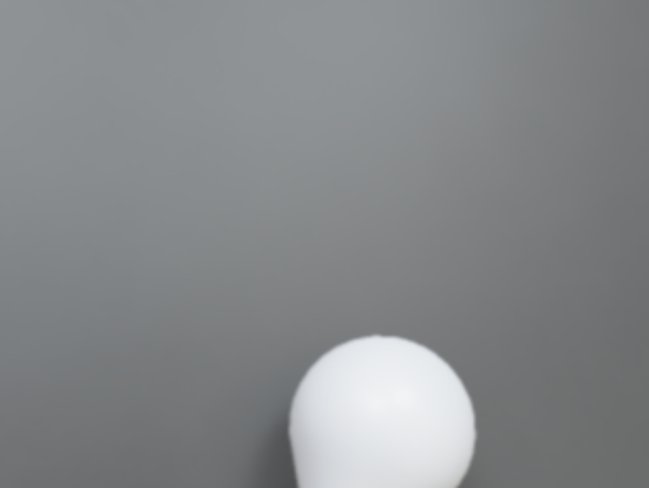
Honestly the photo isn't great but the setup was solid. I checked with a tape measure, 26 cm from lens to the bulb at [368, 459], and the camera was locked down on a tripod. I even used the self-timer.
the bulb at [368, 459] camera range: 26 cm.
